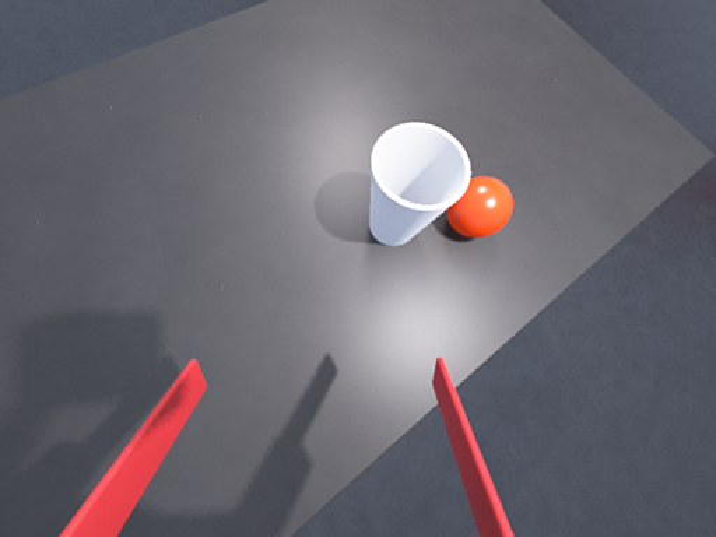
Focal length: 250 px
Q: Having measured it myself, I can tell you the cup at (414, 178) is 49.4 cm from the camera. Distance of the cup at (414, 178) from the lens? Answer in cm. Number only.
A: 49.4
